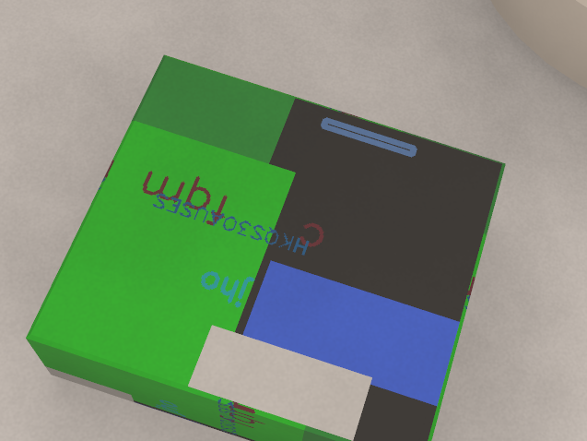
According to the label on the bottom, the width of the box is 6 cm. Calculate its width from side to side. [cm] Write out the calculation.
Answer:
Actual span = 6.0 cm (as stated)
So the width is 6.0 cm.
